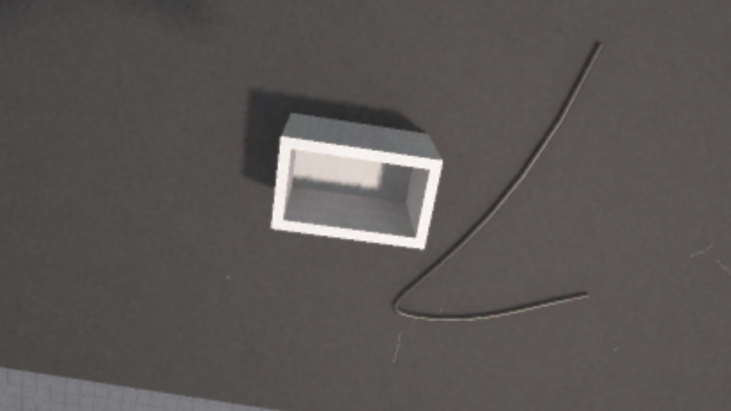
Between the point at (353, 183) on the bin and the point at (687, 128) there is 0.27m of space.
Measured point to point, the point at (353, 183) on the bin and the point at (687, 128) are 0.27m apart.
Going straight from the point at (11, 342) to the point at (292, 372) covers 0.245m.
